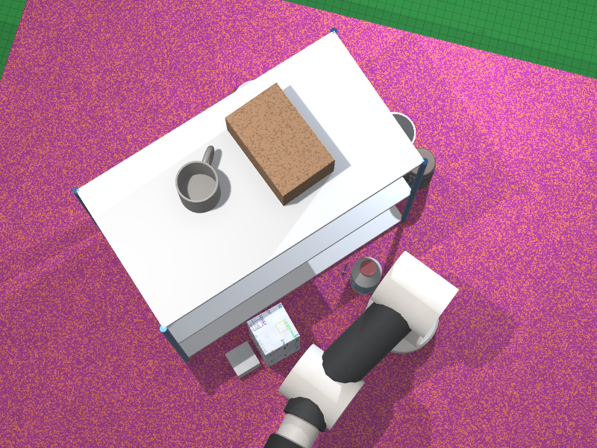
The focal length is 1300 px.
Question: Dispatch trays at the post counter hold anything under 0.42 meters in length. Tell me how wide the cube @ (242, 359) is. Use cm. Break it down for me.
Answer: Distance from the camera ≈ 245.6 cm
Edges: (232, 366), (253, 353)
Size in the image = √((253 − 232)² + (366 − 353)²) = 25 px
Actual size = distance from the camera × size in the image ÷ focal length = 245.6 × 25 ÷ 1300 = 4.7 cm
